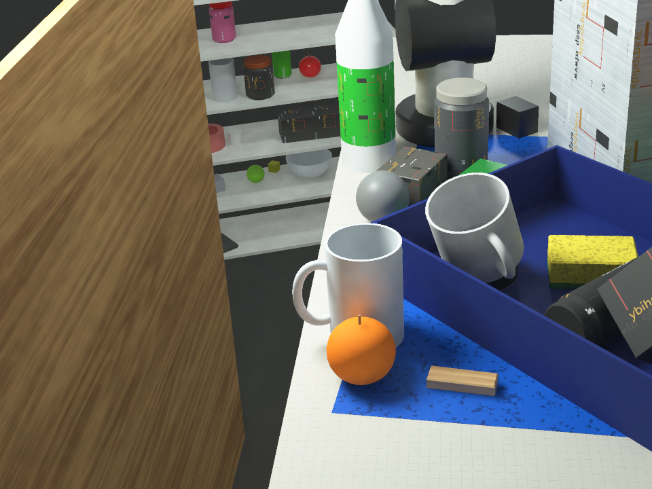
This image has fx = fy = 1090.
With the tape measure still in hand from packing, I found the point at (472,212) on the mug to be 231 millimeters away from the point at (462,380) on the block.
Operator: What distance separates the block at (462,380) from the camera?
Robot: 1054 millimeters
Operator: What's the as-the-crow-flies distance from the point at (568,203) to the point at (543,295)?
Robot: 219 millimeters
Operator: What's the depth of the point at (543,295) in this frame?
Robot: 1195 millimeters
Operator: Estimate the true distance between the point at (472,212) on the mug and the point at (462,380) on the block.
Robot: 231 millimeters
